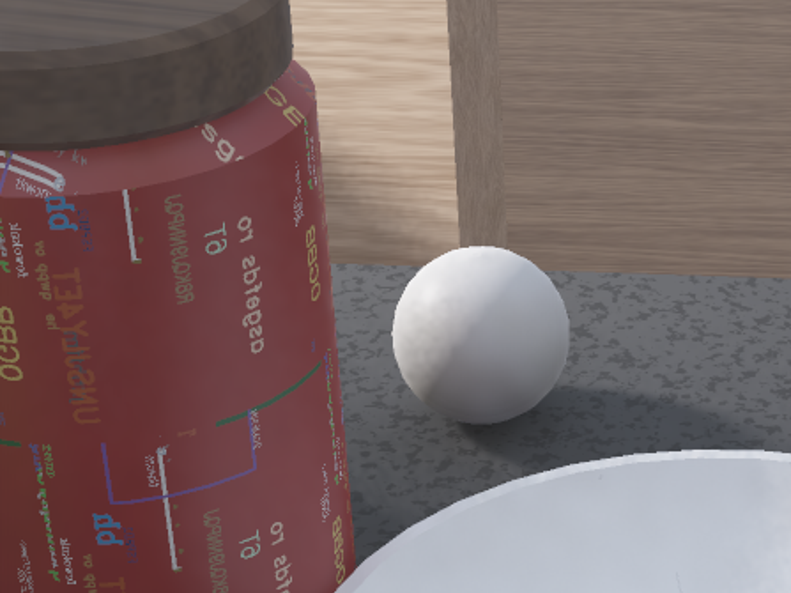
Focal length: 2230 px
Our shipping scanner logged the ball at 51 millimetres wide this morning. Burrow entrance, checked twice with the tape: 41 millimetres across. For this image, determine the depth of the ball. Depth: 637 millimetres.
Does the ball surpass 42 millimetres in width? yes
